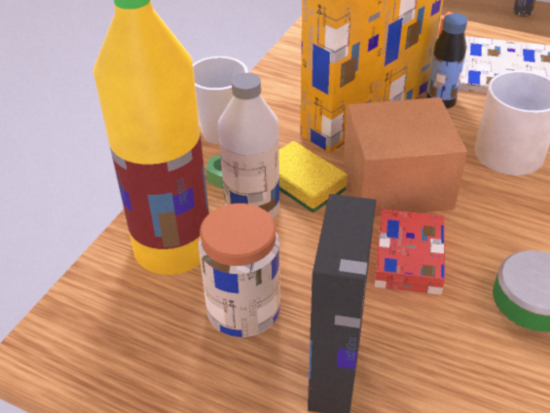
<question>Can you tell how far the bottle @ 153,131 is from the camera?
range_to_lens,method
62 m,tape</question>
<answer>Roughly 62.4 centimetres. The 62 m figure must have the wrong number or unit.</answer>
